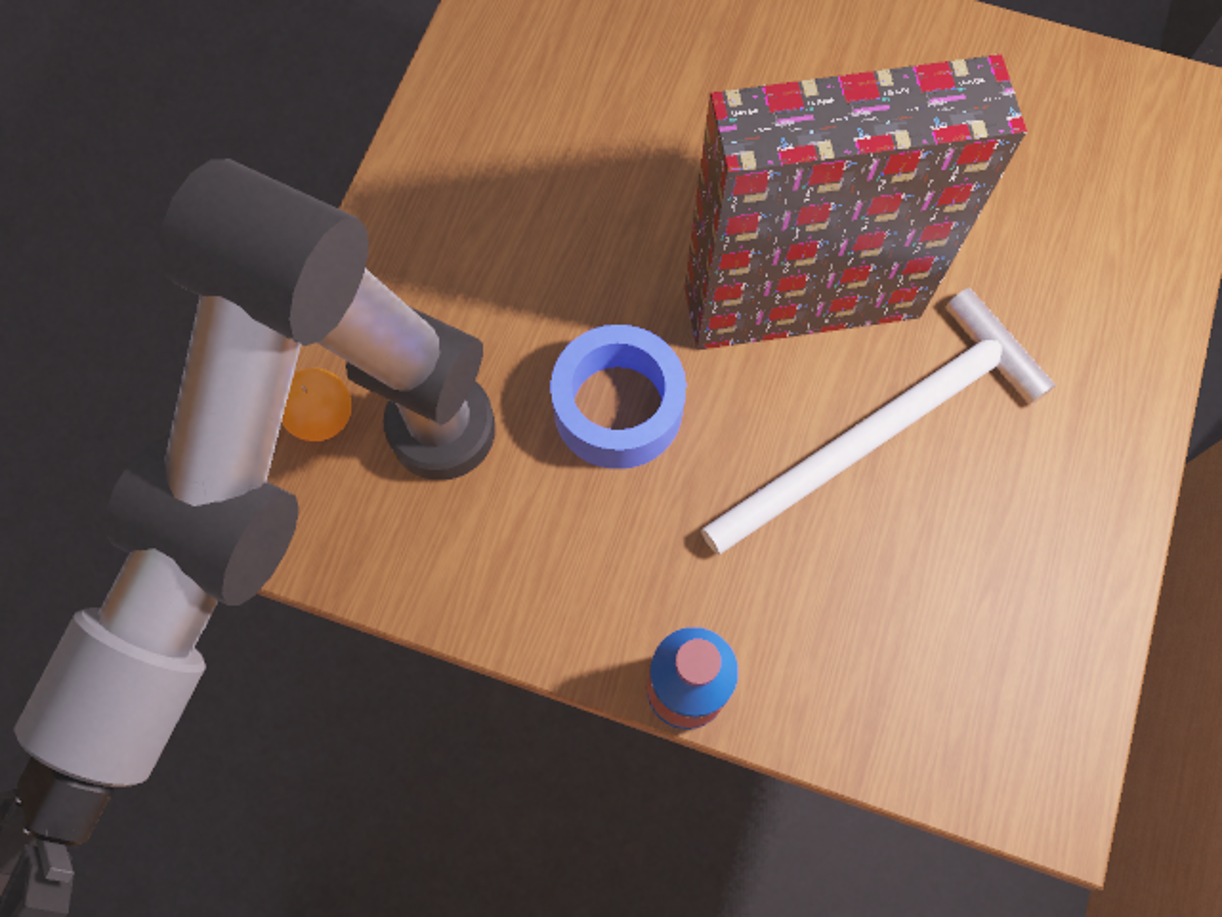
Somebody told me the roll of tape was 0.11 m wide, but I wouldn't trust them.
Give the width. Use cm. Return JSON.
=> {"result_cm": 10.6}
